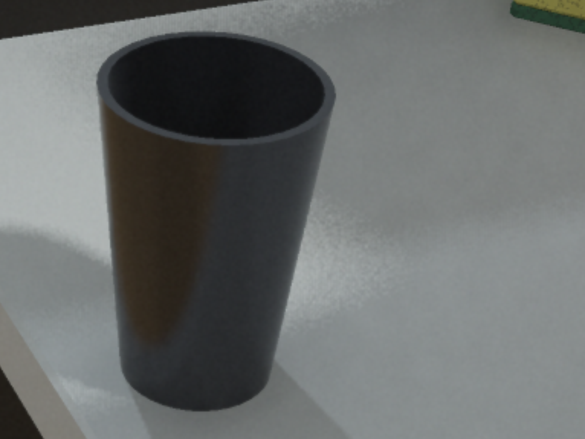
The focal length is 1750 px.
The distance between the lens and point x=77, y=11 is 30.8 inches.
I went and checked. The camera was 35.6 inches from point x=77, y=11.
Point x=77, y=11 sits 35.6 inches from the camera.
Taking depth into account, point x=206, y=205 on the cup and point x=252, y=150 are 1 inch apart.
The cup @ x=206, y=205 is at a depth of 21.2 inches.
